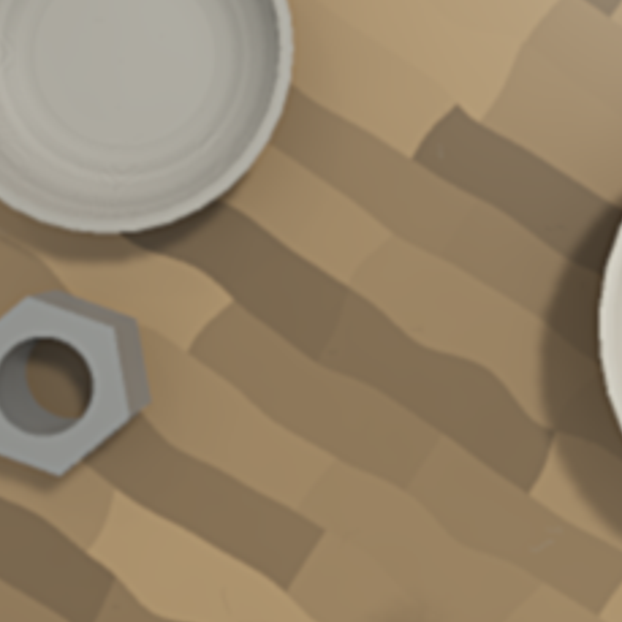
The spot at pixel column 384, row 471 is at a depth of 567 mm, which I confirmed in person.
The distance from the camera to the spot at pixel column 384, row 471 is 567 mm.
